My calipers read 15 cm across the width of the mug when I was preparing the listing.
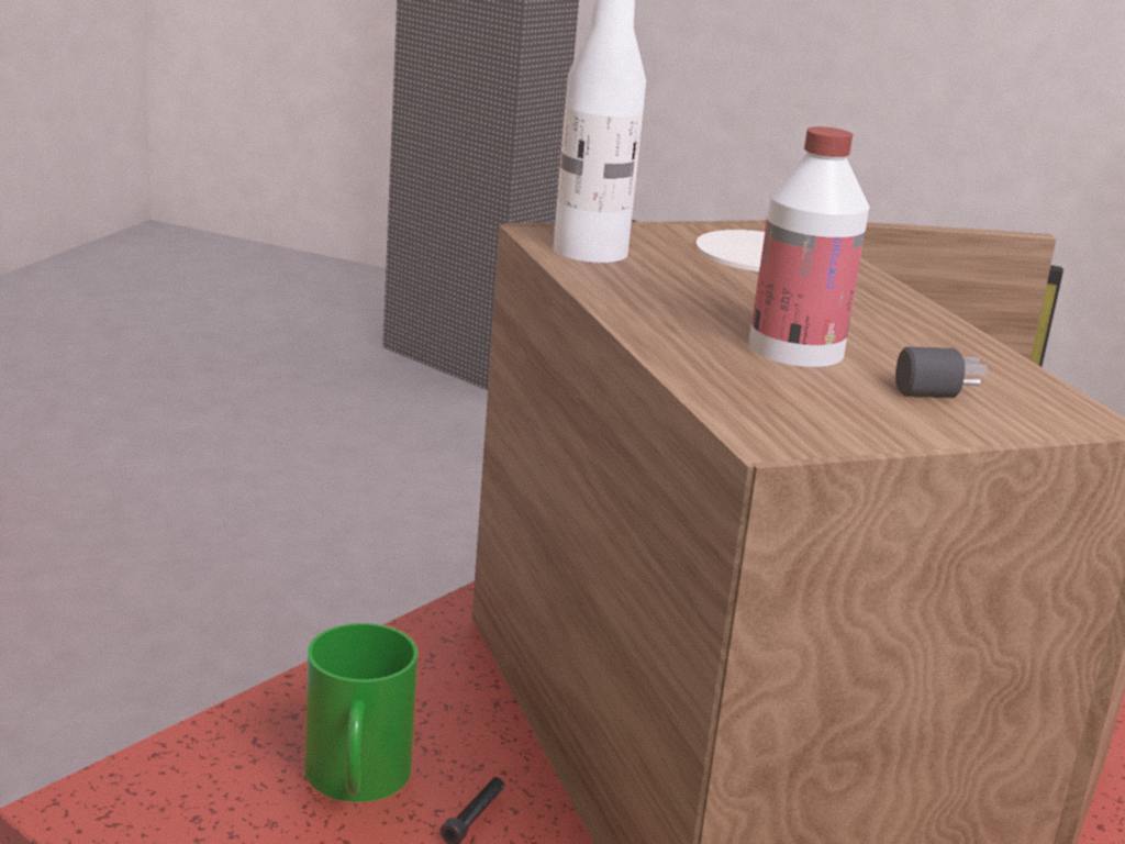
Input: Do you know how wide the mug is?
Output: For the mug, the width is 15 cm.
